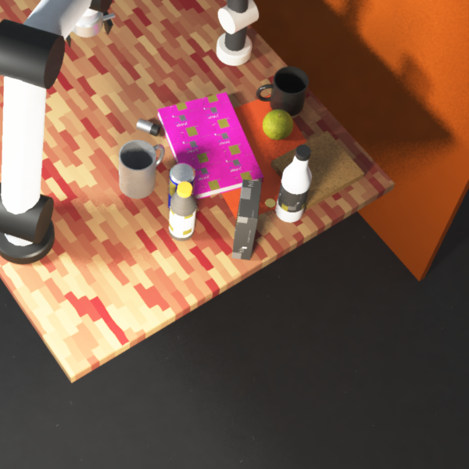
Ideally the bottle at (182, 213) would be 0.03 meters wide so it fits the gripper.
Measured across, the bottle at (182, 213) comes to 0.05 meters.
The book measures 0.17 meters across.
